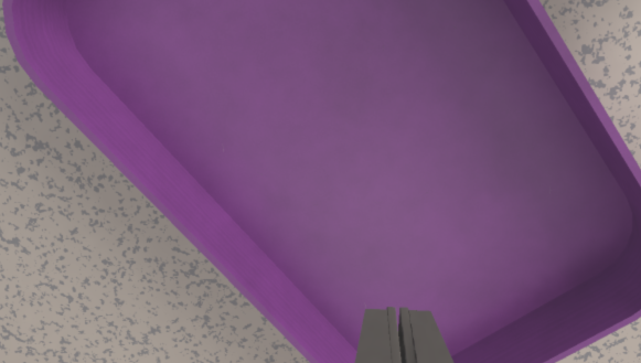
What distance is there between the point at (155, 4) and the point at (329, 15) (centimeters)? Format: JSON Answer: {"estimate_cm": 8.5}
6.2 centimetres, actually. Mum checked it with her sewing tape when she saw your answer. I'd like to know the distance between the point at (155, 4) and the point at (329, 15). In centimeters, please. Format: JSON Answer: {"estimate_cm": 6.2}
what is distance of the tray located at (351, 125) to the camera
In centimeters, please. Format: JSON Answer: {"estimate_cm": 18.5}
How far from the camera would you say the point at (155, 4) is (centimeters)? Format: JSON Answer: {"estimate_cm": 17.6}
